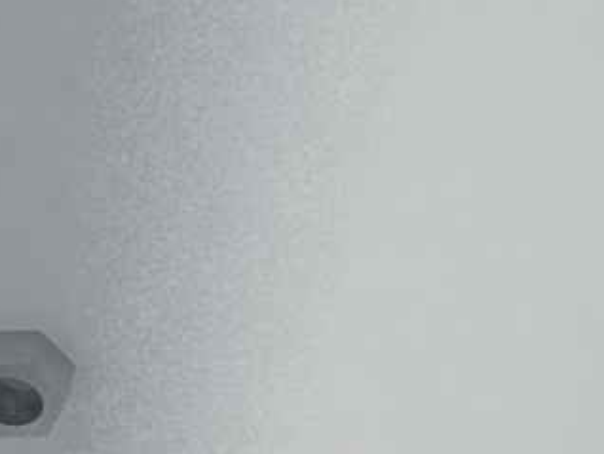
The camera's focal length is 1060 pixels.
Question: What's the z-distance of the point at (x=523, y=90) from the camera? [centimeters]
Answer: 11.7

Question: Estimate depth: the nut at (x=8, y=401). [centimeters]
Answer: 14.2

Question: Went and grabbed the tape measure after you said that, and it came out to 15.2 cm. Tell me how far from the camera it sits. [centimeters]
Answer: 15.2

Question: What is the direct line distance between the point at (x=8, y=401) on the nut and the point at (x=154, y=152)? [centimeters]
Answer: 4.6

